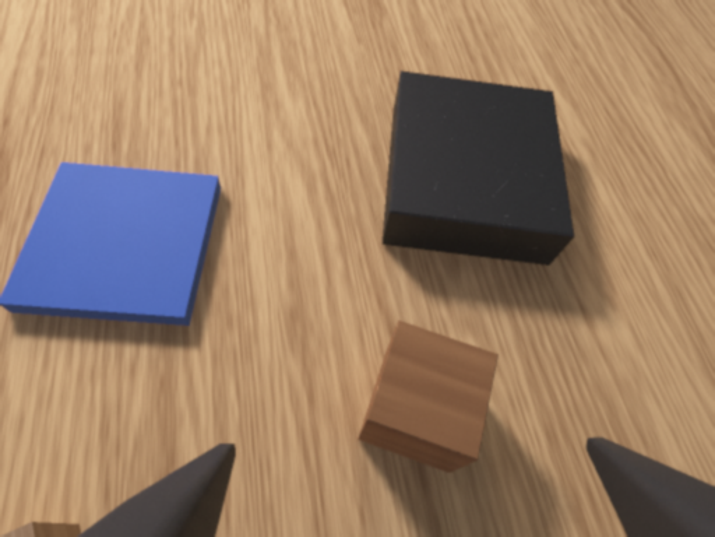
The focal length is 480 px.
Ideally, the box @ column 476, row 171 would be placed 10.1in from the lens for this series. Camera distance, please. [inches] about 8.2in
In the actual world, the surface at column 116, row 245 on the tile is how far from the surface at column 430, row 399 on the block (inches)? about 5.5in
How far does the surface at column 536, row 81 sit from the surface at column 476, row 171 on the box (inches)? about 4.3in
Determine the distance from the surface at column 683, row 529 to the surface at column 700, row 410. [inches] about 5.6in
